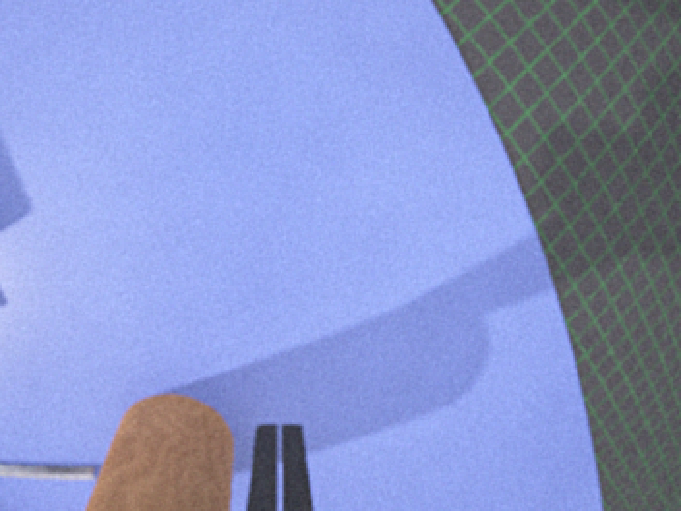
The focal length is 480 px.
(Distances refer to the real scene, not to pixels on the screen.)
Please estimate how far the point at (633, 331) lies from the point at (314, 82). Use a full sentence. Measured in 3D, the distance from the point at (633, 331) to the point at (314, 82) is 5.4 inches.
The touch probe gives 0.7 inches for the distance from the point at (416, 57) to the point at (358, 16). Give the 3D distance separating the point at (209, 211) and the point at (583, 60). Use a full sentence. The 3D distance between the point at (209, 211) and the point at (583, 60) comes to 4.6 inches.
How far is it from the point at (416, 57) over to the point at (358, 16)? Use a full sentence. From the point at (416, 57) to the point at (358, 16) it is 0.7 inches.
